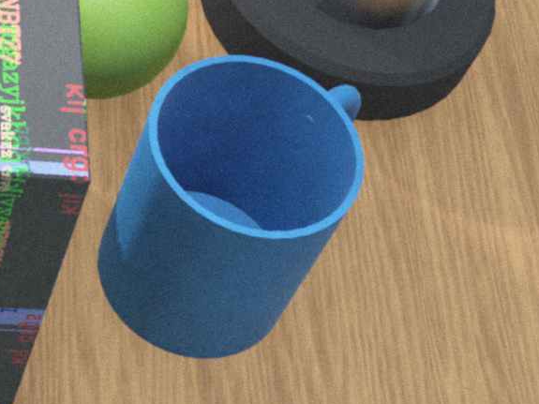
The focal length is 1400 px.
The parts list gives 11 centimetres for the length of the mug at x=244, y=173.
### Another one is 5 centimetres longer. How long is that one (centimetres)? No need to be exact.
16 centimetres

